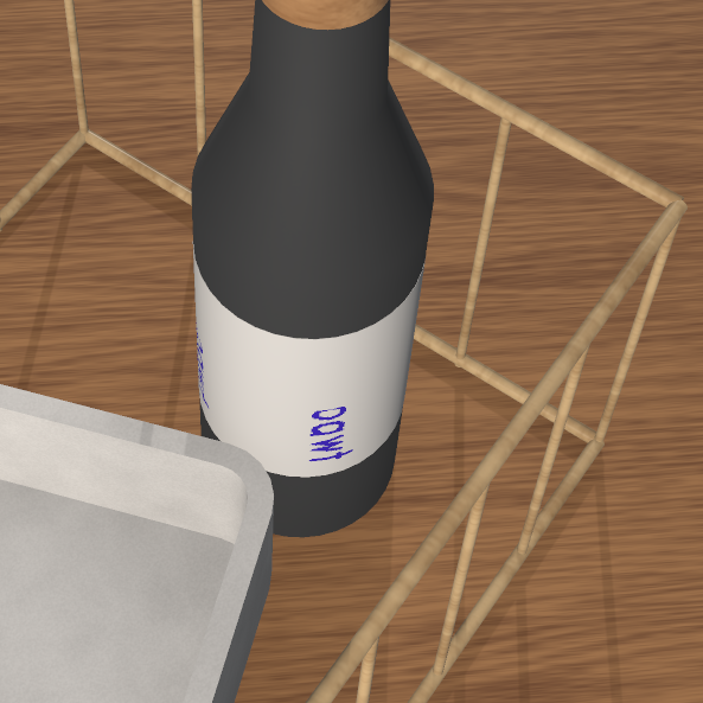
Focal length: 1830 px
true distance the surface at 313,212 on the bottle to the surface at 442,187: 21cm
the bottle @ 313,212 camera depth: 42cm
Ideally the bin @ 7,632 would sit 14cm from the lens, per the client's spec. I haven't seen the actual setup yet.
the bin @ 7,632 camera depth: 53cm
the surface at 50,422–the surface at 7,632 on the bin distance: 7cm
